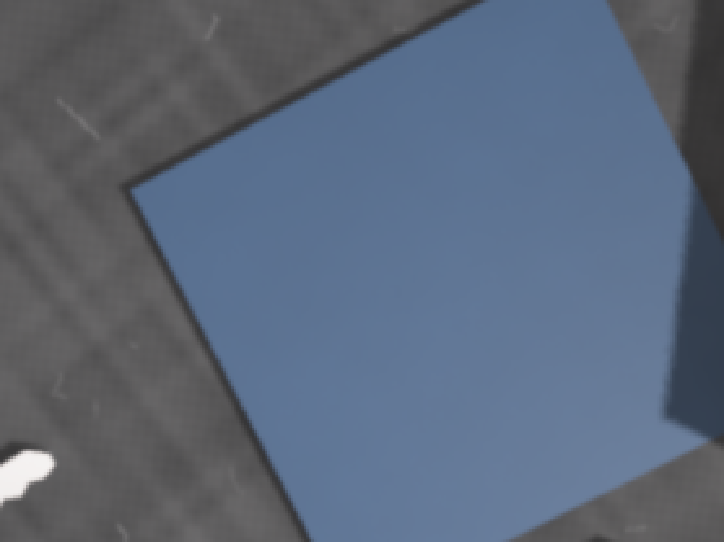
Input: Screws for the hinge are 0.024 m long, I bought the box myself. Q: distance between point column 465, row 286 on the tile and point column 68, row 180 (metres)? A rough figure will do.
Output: 0.07 m
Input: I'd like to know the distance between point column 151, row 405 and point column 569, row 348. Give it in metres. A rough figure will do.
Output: 0.07 m
